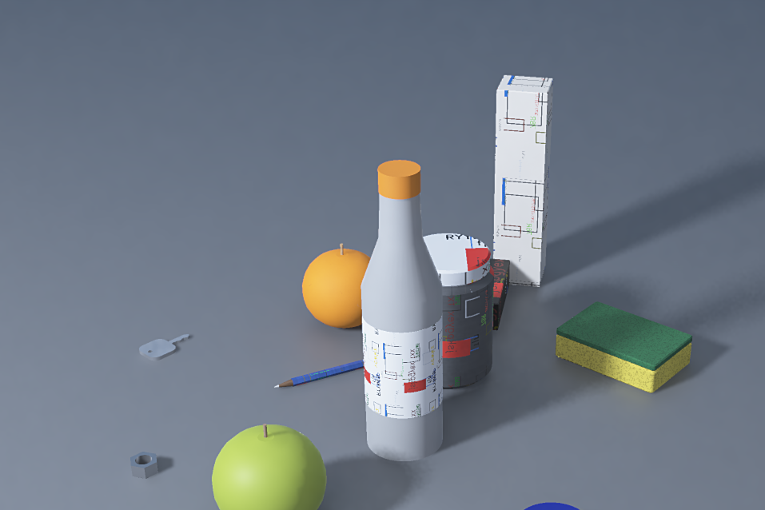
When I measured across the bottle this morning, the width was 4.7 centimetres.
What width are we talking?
4.7 centimetres
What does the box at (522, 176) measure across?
4 centimetres
